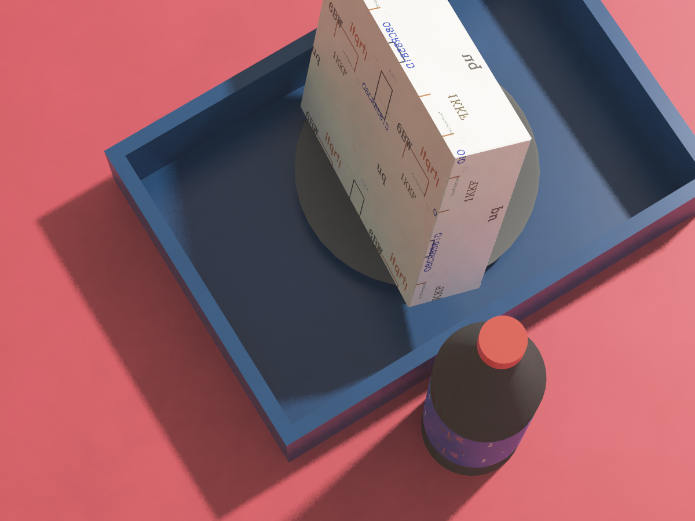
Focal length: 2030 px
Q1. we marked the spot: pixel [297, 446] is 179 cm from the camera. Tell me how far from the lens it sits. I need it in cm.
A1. 179 cm.

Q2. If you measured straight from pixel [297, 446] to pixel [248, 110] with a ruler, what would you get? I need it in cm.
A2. 33 cm.

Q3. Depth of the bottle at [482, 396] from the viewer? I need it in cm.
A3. 159 cm.

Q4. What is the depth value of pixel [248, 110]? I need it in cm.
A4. 191 cm.

